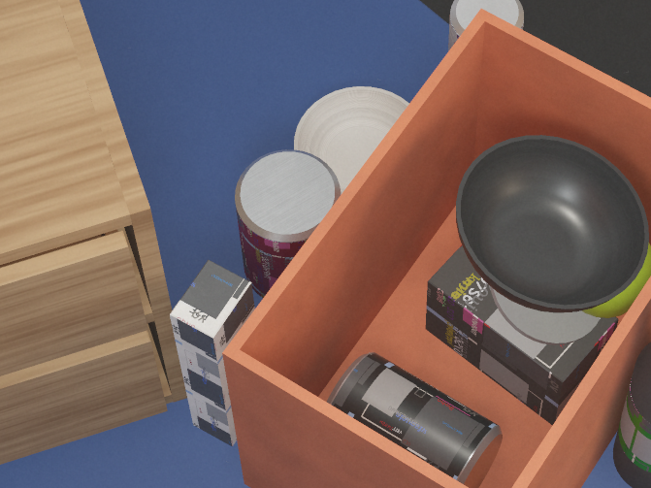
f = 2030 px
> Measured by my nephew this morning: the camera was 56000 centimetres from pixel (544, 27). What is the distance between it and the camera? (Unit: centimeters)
It looks closer to 242 centimetres, so I'd double-check that 56000 centimetres.
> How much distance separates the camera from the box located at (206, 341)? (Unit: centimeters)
129 centimetres
